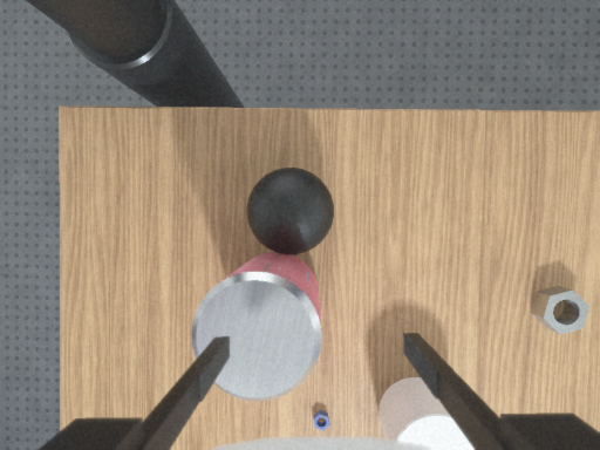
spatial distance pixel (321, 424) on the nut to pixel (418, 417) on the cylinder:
9.4 centimetres
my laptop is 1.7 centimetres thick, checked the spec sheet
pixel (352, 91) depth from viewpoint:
107.2 centimetres
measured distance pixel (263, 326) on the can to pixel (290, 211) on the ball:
7.8 centimetres
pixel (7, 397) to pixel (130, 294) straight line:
130 centimetres
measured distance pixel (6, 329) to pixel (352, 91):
138.5 centimetres
